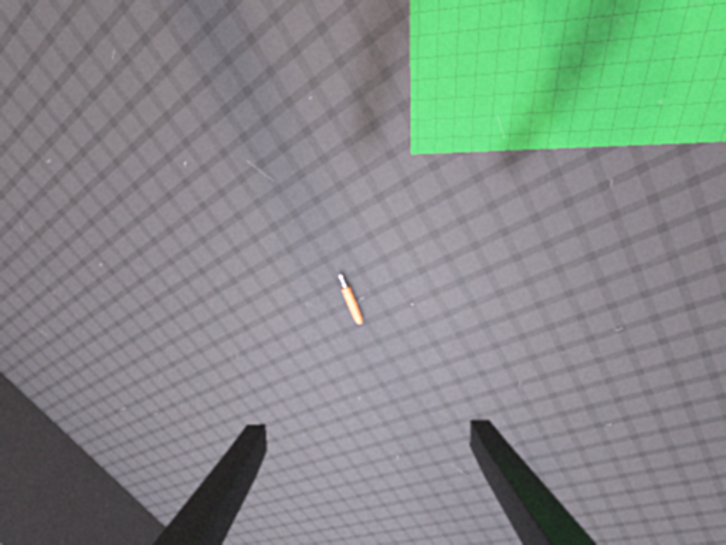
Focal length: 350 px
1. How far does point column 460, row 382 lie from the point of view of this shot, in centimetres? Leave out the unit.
34.4
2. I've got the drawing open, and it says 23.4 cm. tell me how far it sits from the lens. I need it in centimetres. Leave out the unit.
23.4
